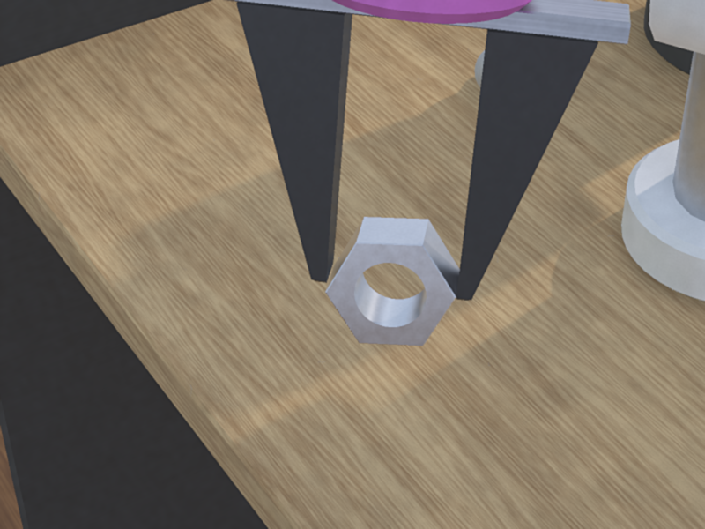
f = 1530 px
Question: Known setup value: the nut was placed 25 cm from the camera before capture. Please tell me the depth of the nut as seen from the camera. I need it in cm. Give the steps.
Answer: Depth = 25.0 cm (given)
Answer: 25.0 cm
